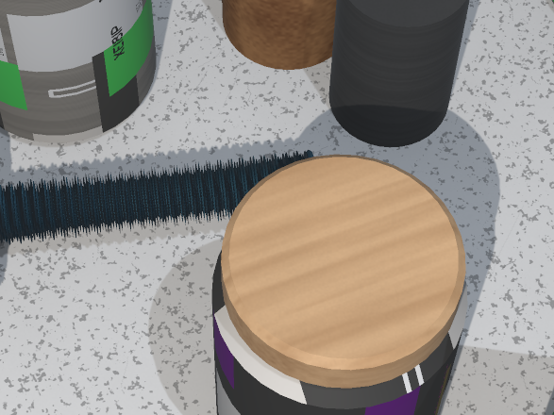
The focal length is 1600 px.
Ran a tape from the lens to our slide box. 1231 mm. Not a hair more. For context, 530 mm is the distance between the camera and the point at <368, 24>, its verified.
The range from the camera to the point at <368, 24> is 530 mm.
